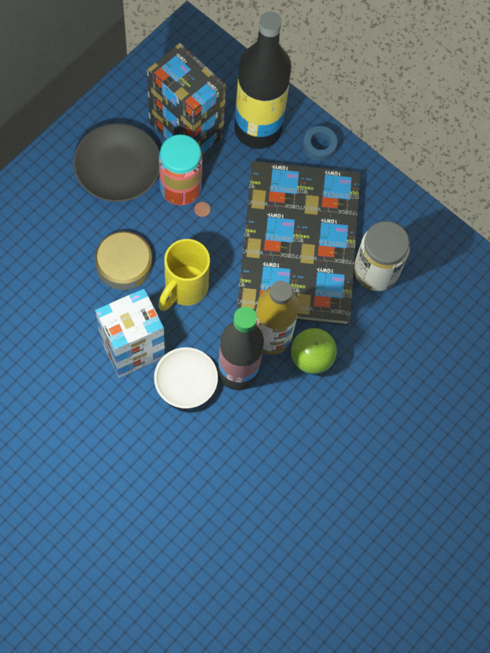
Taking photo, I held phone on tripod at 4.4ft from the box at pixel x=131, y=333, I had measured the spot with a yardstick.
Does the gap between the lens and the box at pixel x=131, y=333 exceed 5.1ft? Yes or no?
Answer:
No.
